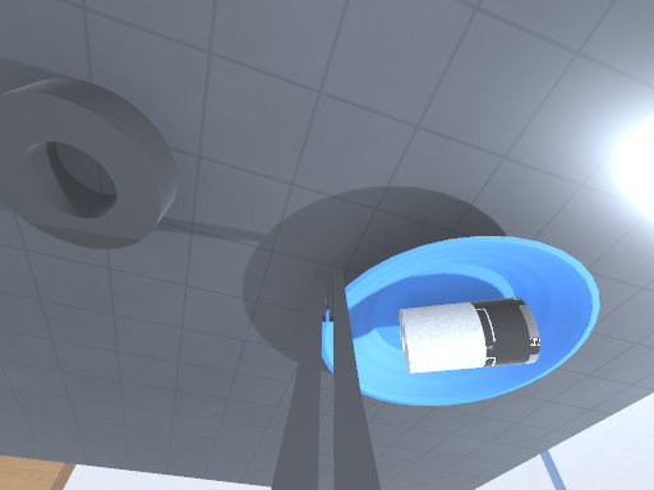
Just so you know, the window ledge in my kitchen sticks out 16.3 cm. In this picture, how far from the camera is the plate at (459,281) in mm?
176 mm

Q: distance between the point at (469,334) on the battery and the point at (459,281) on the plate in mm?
29 mm

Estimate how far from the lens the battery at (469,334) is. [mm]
160 mm

